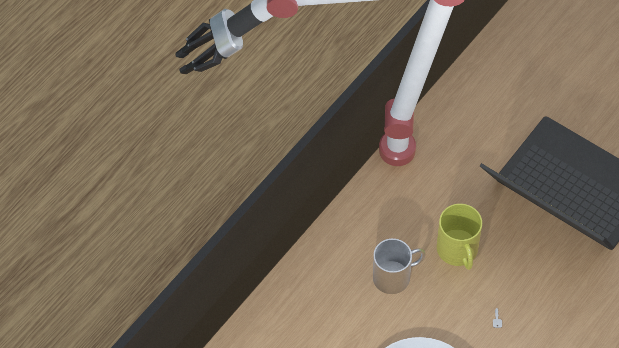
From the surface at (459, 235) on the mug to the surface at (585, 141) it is 0.38 m.
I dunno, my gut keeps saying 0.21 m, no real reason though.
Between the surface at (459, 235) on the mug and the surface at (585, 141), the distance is 0.38 m.
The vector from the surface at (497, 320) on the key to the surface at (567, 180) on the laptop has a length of 0.39 m.
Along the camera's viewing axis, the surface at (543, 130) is 3.58 m out.
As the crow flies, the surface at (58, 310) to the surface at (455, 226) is 1.39 m.
